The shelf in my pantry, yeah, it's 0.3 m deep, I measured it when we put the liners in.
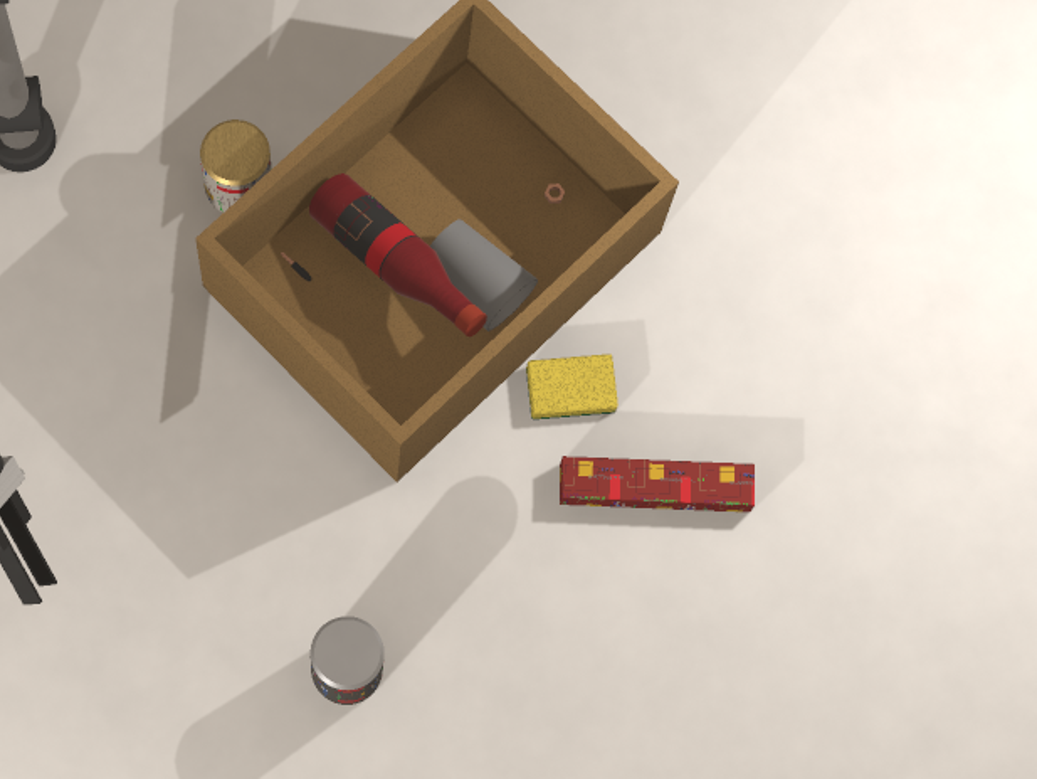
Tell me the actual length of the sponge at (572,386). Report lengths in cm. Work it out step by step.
Depth: about 293.9 cm
Edges: (527, 390), (615, 383)
Apparent span = sqrt((615 - 527)^2 + (390 - 383)^2) = 88 px
Focal length: about 2780 px
Actual span = depth * apparent span / focal length = 293.9 * 88 / 2780 = 9.3 cm
